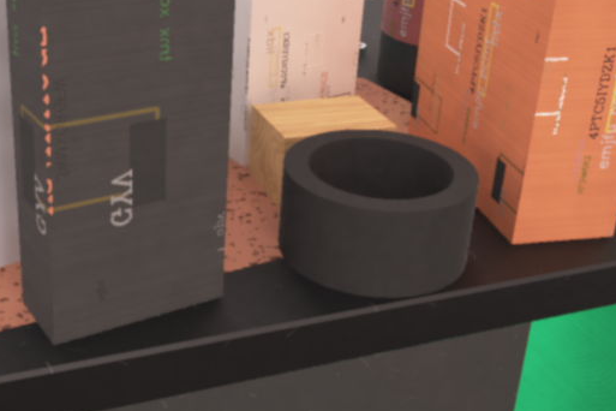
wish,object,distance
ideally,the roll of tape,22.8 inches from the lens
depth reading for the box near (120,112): 16.4 inches
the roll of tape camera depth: 18.9 inches
